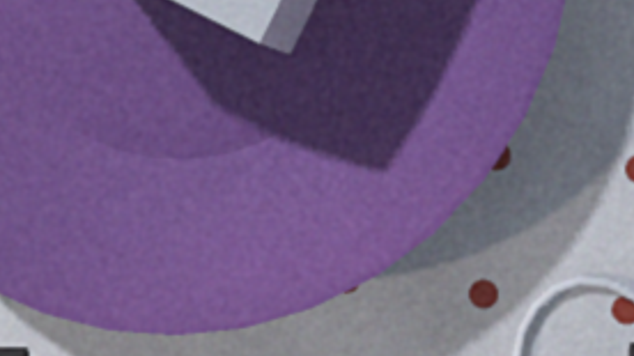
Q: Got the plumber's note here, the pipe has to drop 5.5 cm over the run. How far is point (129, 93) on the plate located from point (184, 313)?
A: Approx. 7.2 cm
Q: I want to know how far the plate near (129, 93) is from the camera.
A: Approx. 27.2 cm
